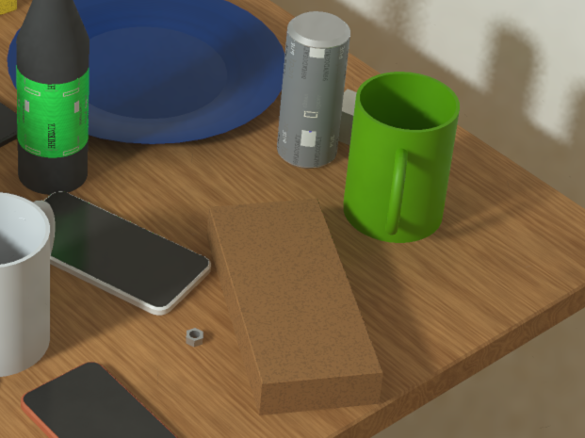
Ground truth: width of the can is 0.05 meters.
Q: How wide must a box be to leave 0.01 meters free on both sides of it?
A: 0.07 meters
